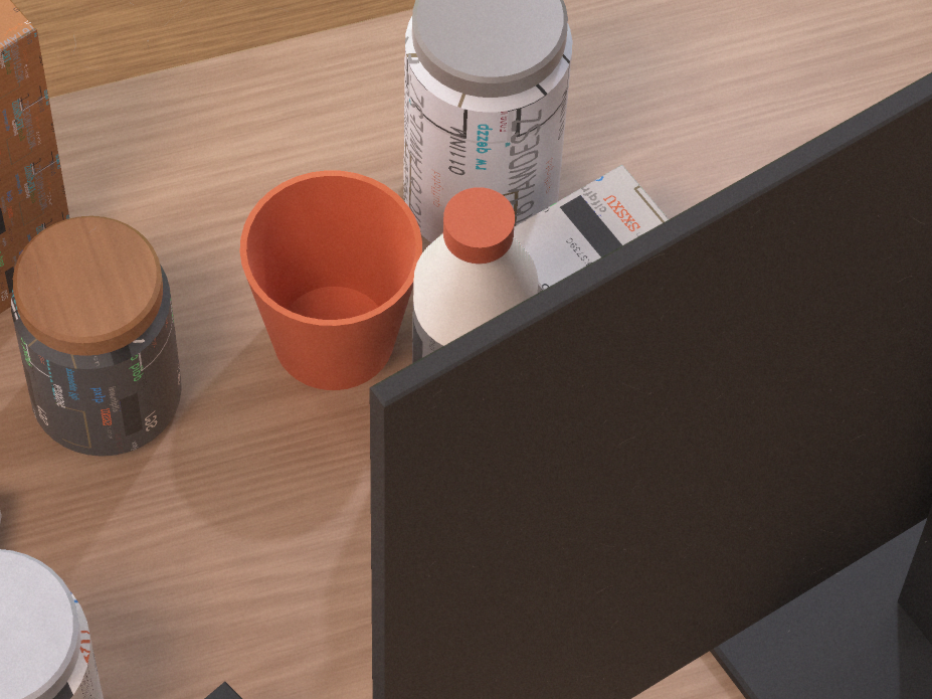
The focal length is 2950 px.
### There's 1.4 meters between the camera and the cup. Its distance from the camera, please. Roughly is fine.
1.4 meters

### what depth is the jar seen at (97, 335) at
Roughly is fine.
1.3 meters

